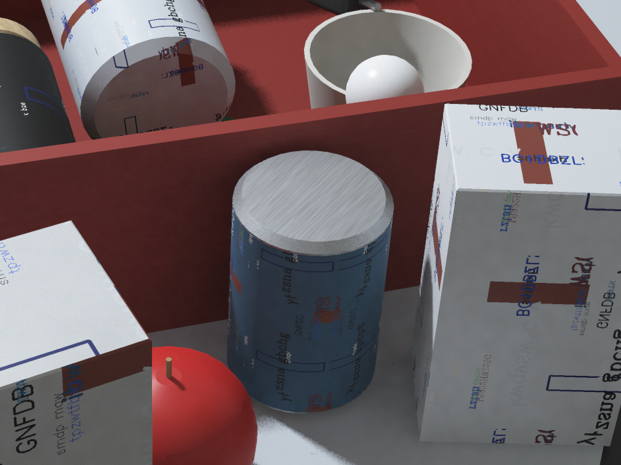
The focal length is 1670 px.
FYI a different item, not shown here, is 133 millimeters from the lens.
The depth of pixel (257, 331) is 778 millimeters.
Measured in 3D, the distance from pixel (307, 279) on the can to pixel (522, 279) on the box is 95 millimeters.
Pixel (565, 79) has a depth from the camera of 828 millimeters.
